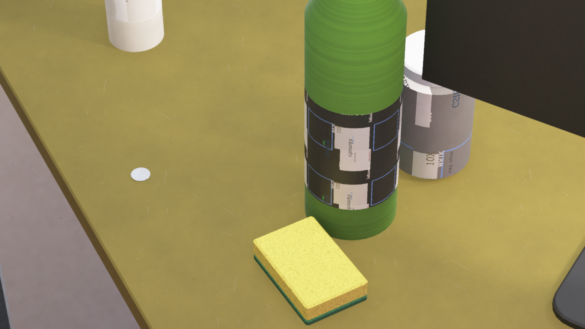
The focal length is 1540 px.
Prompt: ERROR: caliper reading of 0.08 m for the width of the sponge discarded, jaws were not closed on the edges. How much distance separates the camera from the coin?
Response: 1.51 m

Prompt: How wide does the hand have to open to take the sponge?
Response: 0.07 m

